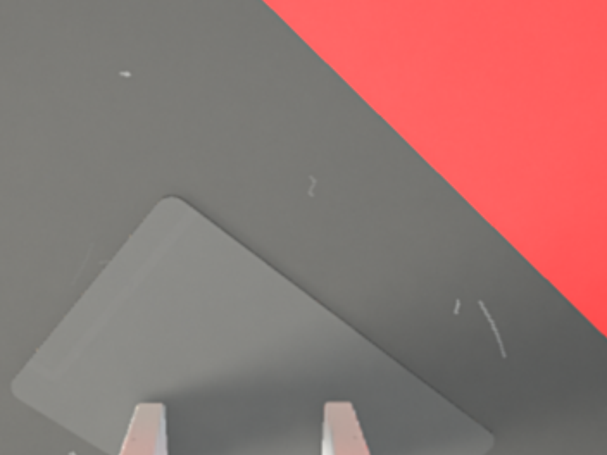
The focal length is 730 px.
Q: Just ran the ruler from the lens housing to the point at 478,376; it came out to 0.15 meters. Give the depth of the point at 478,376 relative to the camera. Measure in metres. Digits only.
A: 0.15
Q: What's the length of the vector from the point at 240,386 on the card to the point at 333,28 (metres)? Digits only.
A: 0.071
